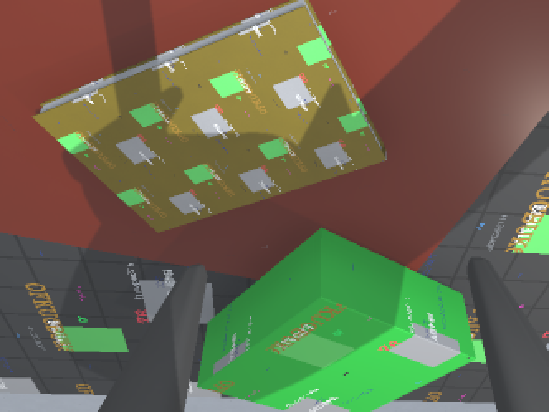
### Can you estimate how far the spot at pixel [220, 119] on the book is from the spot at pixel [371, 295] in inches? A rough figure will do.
7 inches

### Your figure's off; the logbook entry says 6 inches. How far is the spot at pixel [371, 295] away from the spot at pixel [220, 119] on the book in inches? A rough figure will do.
6 inches

